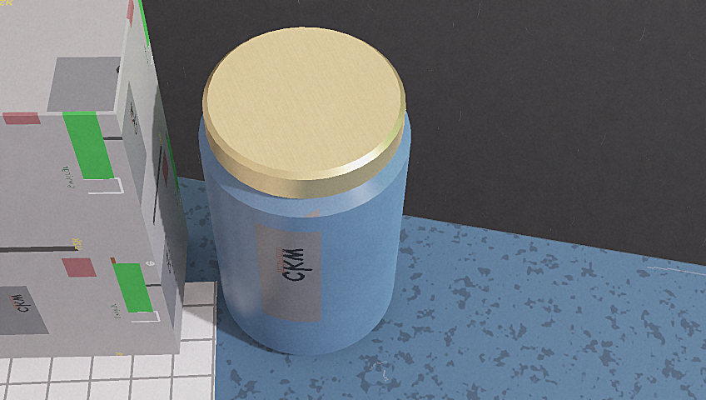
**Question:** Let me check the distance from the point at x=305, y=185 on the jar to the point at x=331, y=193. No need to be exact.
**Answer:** approximately 1 cm

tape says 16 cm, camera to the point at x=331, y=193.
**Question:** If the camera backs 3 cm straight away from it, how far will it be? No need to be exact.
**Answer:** 19 cm

